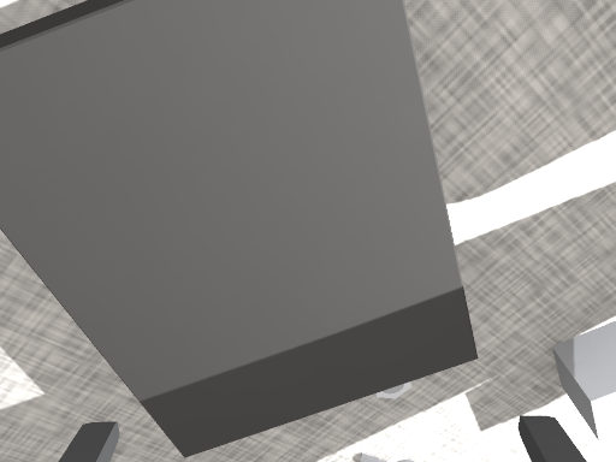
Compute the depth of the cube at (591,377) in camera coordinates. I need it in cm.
29 cm
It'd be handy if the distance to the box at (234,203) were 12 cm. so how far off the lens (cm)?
19 cm
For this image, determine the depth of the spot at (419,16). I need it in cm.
20 cm
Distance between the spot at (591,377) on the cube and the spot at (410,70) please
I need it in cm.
20 cm
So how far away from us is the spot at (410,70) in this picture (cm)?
18 cm
